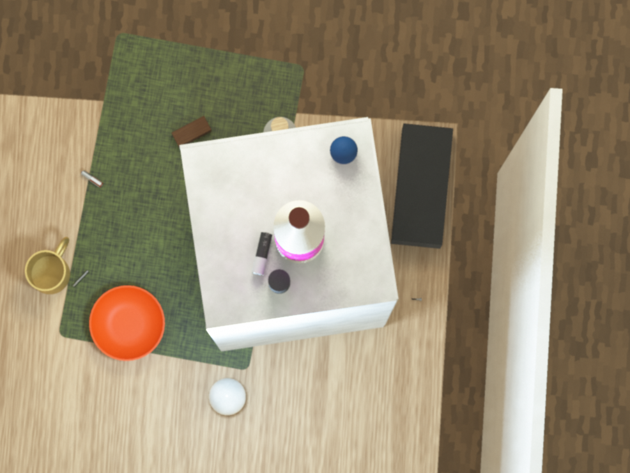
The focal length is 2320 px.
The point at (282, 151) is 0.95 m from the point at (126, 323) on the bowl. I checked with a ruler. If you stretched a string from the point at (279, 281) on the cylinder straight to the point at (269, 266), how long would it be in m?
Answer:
0.07 m
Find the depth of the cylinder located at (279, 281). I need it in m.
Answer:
4.66 m
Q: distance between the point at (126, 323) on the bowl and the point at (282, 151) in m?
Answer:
0.95 m
